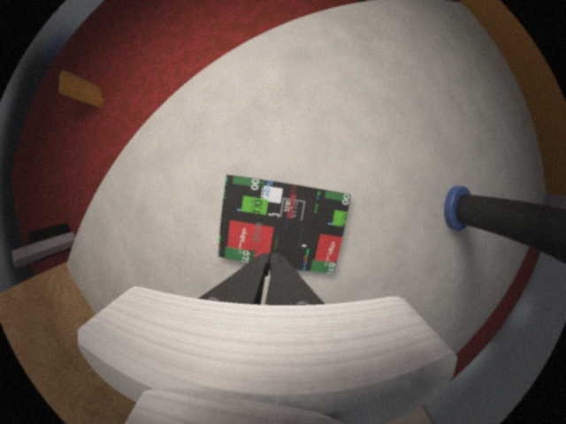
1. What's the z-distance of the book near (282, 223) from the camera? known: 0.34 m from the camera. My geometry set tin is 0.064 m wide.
0.34 m
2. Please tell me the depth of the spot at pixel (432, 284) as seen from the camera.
0.383 m
